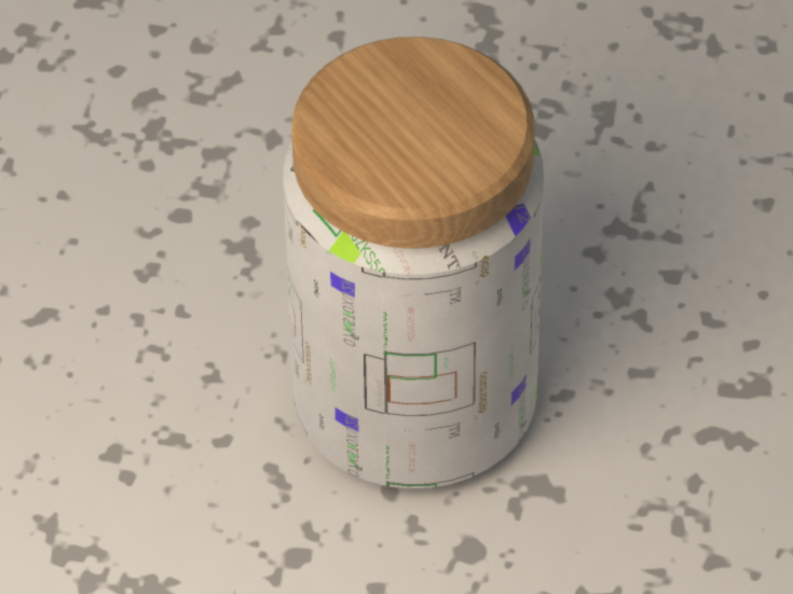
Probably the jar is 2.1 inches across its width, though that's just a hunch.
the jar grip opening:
2.6 inches
